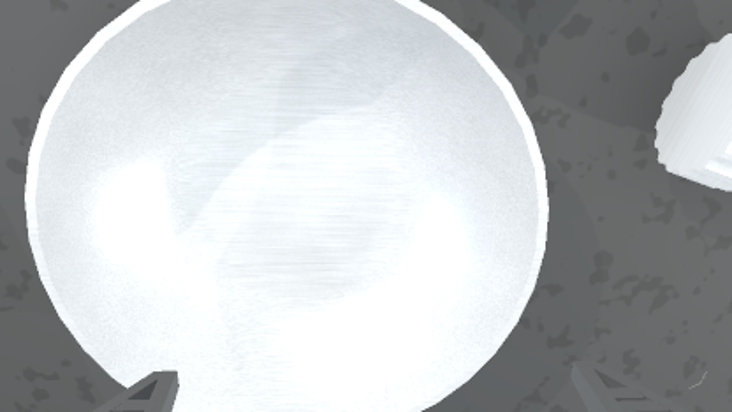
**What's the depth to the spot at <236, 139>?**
About 23 cm

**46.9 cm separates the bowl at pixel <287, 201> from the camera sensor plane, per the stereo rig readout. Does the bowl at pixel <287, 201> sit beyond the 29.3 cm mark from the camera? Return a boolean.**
True

